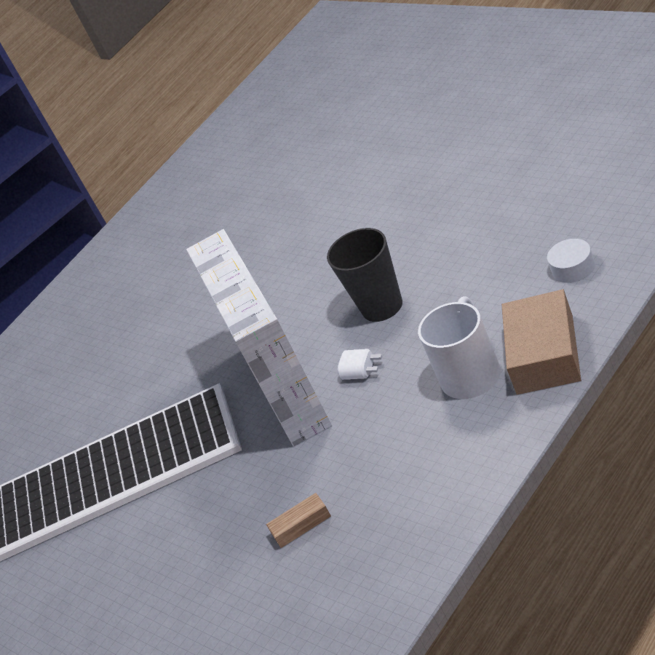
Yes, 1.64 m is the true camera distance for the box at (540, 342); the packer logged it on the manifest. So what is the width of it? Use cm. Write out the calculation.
Distance ≈ 164.0 cm (given)
Opposite edges: (505, 349), (574, 334)
Span in pixels = √((574 - 505)² + (349 - 334)²) = 71 px
Focal length ≈ 1390 px
True span = distance · span in pixels / focal length = 164.0 · 71 / 1390 = 8.4 cm
